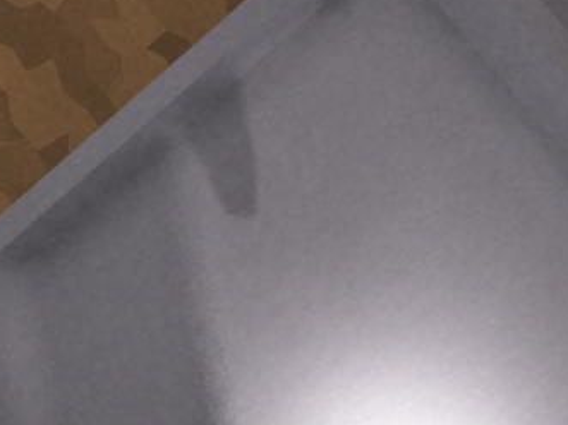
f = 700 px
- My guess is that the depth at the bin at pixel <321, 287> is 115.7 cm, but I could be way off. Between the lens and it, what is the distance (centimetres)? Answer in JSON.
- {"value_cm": 25}
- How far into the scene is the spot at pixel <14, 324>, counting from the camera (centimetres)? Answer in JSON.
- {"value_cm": 25.3}
